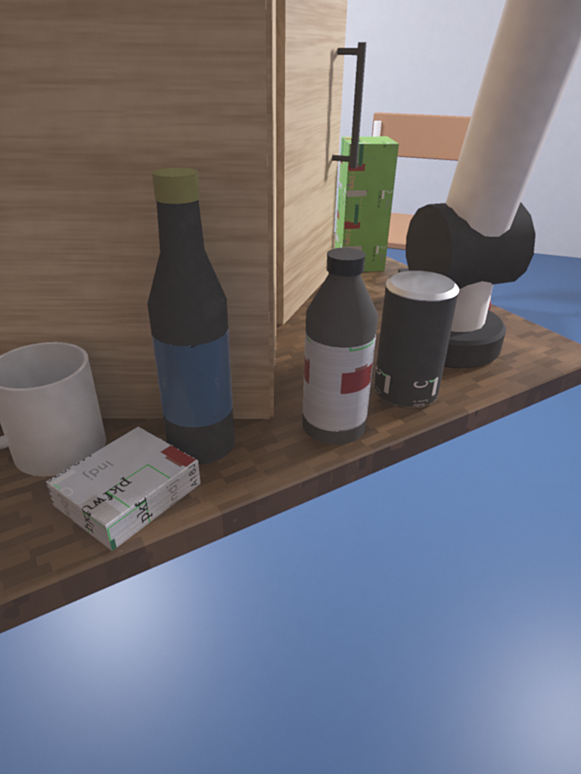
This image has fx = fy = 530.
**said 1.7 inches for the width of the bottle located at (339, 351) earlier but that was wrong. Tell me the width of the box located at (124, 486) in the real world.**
3.5 inches.

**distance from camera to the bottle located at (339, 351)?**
16.9 inches.

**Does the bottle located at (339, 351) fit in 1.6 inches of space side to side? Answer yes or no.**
No.

